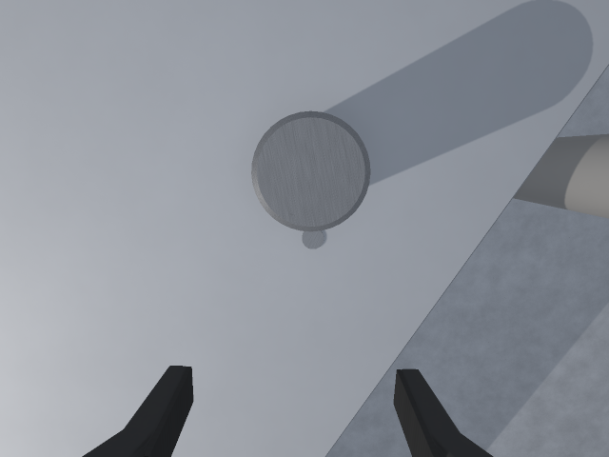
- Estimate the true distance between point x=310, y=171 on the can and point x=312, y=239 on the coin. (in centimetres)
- 12.7 centimetres.
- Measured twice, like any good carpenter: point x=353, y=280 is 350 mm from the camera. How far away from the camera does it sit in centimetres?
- 35 centimetres.
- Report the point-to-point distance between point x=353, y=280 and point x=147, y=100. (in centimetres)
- 24.8 centimetres.
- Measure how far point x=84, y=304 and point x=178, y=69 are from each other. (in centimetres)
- 24.1 centimetres.
